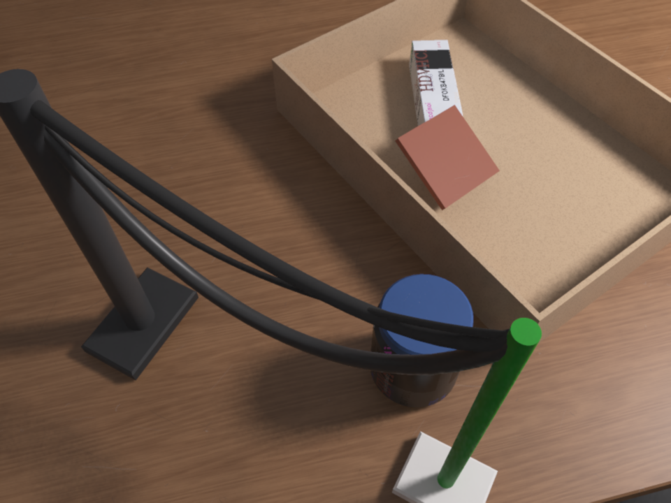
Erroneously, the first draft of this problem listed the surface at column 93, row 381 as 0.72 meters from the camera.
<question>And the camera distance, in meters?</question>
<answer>About 0.573 meters.</answer>
